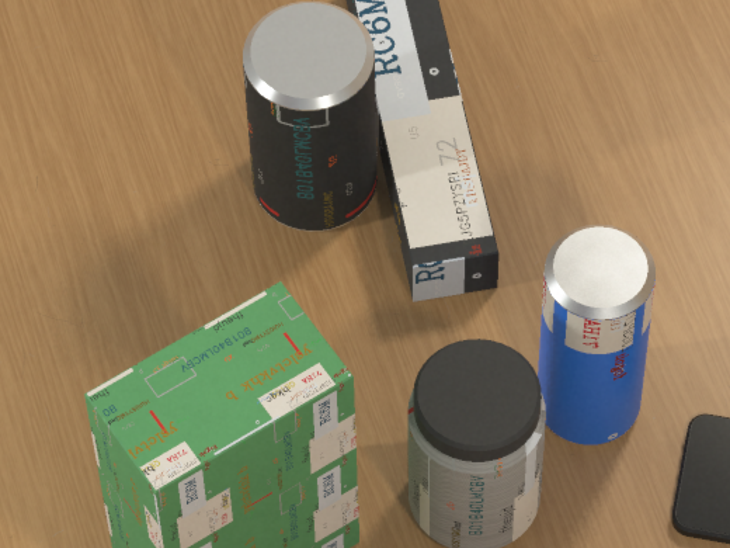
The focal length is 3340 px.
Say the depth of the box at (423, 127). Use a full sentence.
The box at (423, 127) is at a depth of 175 centimetres.

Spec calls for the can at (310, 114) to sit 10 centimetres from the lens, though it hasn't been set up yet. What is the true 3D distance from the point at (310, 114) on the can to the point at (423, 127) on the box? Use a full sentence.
Measured in 3D, the distance from the point at (310, 114) on the can to the point at (423, 127) on the box is 11 centimetres.

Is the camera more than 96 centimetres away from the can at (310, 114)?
yep

